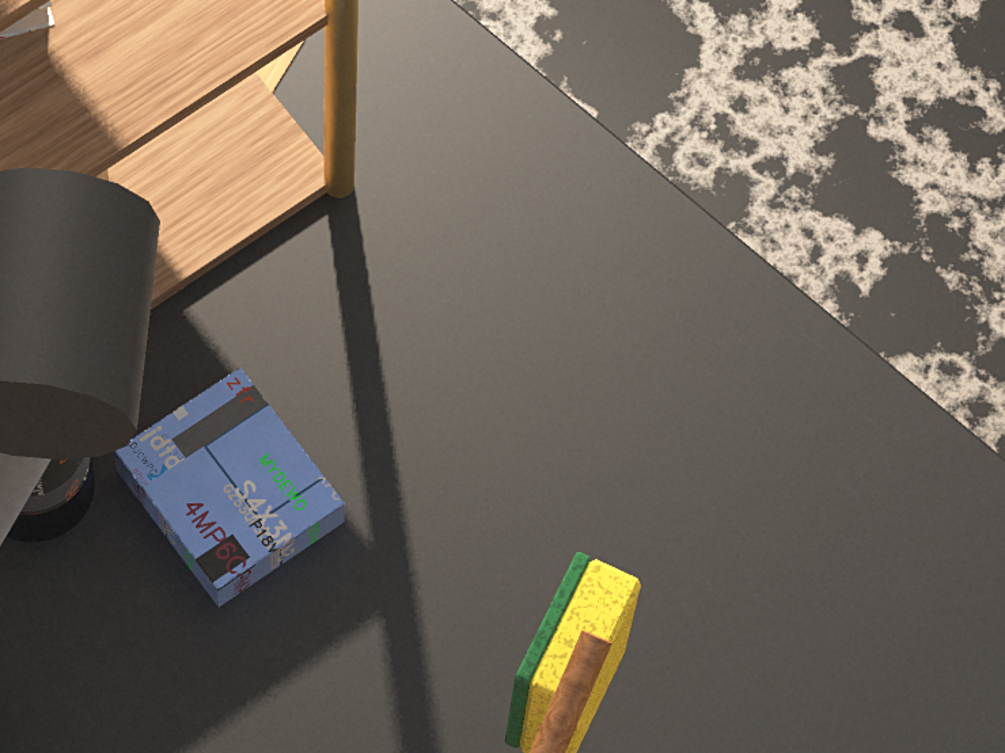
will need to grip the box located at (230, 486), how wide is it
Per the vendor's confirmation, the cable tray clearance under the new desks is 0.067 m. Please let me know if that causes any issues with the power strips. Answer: about 0.08 m
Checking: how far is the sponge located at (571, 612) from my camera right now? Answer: about 1.45 m
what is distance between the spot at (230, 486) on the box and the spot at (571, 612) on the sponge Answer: about 0.46 m
